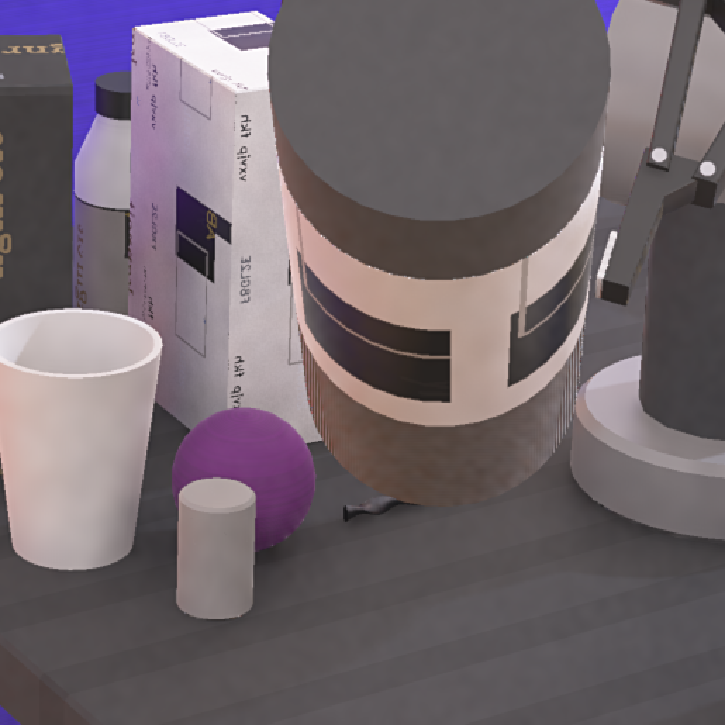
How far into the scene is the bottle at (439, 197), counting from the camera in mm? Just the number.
806

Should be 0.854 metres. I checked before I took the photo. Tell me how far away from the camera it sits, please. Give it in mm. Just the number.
854

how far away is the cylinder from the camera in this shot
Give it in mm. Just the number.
1269

